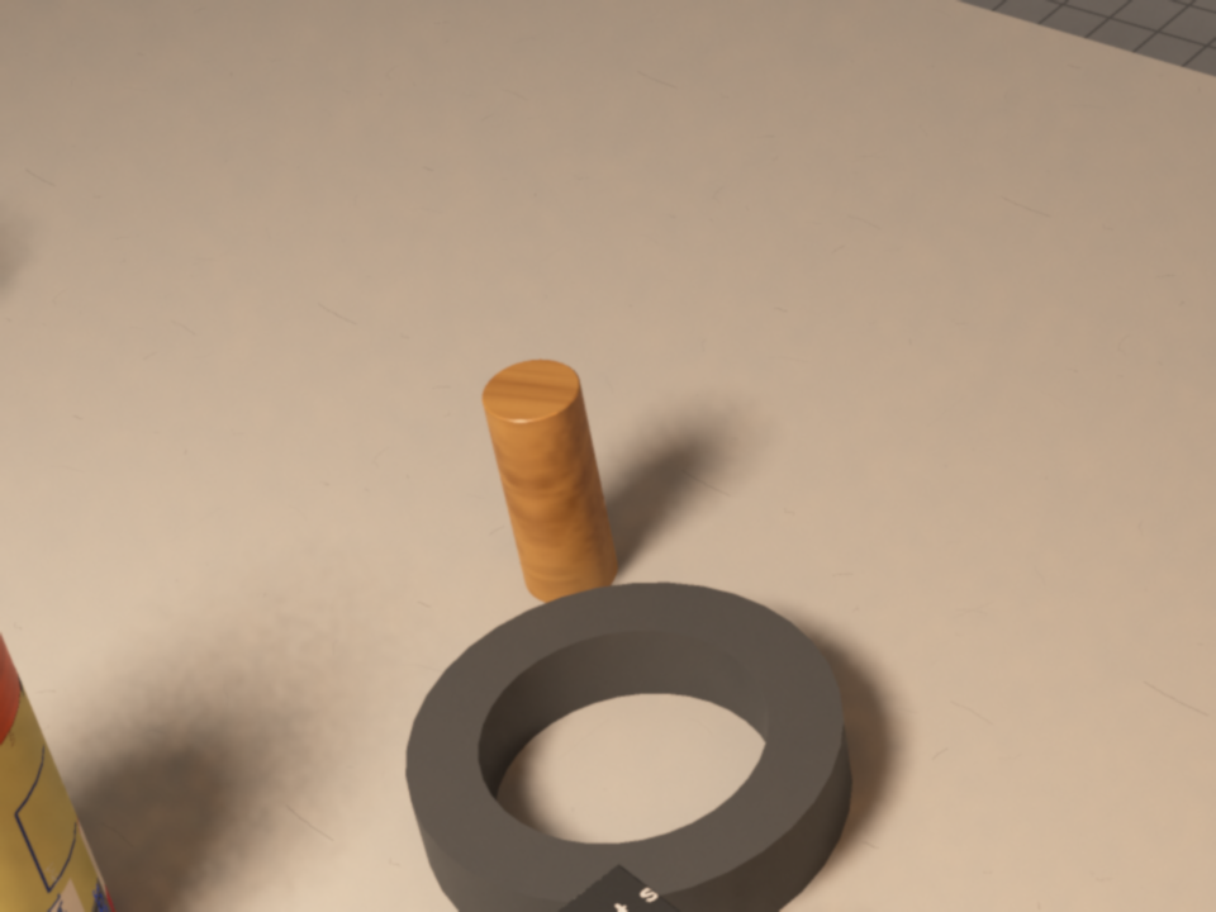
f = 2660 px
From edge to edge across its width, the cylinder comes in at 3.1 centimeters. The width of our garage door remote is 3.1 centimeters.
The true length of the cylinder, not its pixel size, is 8 centimeters.
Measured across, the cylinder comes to 3.1 centimeters.
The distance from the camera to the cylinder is 83.5 centimeters.
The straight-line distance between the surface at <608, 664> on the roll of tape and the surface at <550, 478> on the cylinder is 6.1 centimeters.
